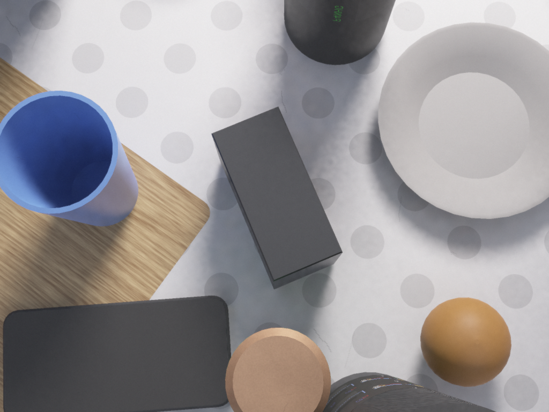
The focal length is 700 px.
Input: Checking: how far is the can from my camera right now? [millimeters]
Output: 349 millimetres
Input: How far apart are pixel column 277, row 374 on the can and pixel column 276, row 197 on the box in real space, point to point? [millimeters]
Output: 120 millimetres
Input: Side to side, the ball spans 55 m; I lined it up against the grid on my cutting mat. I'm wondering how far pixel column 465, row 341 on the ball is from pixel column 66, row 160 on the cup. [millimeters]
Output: 285 millimetres
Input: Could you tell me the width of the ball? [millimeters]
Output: That 55 m doesn't fit this picture. I'd estimate 55 millimetres.
